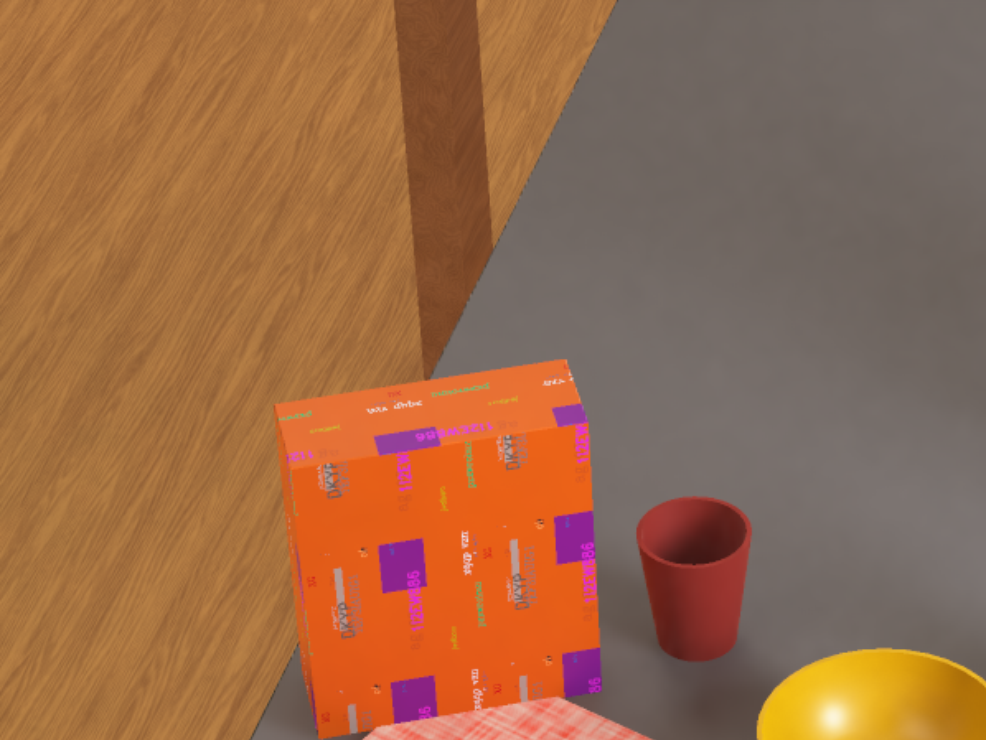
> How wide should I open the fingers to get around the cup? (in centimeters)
6 centimeters.
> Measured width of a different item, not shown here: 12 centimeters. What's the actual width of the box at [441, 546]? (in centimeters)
17 centimeters.
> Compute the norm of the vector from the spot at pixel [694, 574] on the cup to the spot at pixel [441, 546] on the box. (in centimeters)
15 centimeters.
